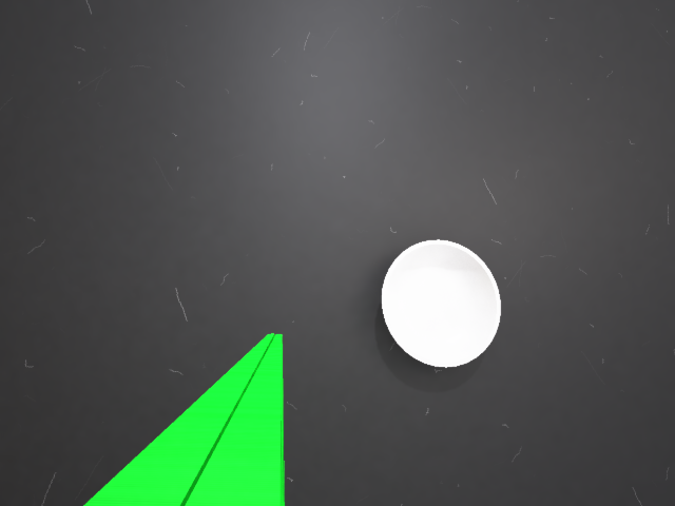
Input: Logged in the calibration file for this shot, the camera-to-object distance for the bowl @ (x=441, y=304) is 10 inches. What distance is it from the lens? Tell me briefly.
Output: I'll go with the given 10 inches.
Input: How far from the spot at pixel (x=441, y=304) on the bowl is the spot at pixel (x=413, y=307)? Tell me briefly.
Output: Straight line: 1.1 inches.
